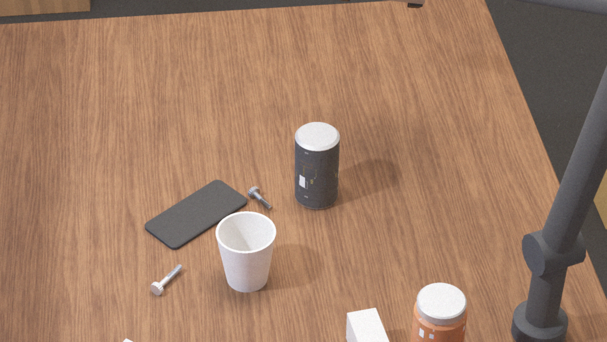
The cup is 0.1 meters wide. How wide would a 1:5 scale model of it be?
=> 0.02 meters
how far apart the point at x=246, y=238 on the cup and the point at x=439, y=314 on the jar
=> Around 0.47 meters
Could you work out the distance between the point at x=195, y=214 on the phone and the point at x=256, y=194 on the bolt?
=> Around 0.13 meters
